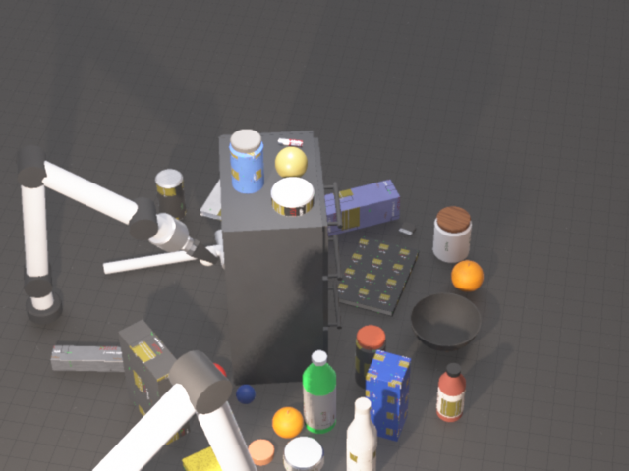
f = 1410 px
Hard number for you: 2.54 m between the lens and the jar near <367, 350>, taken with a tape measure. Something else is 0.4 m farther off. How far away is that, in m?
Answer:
2.94 m
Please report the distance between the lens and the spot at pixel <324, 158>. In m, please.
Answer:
3.07 m
